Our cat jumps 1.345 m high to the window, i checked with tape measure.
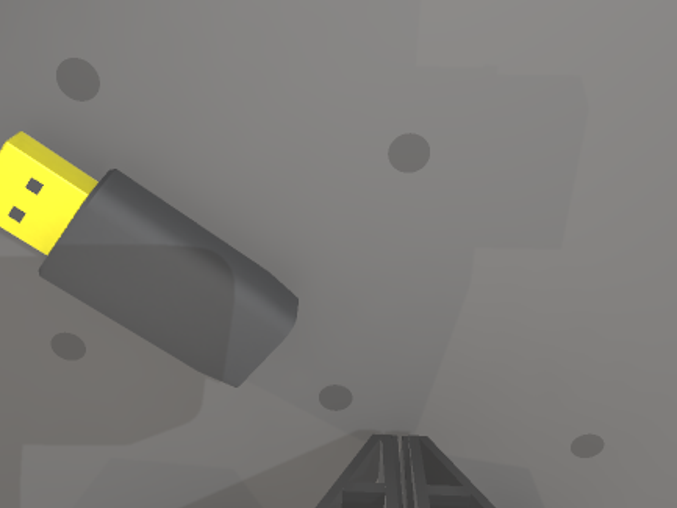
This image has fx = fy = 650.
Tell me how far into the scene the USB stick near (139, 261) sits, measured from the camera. It's about 0.086 m away.
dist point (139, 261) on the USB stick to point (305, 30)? Looks like 0.037 m.
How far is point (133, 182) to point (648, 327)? It comes to 0.08 m.
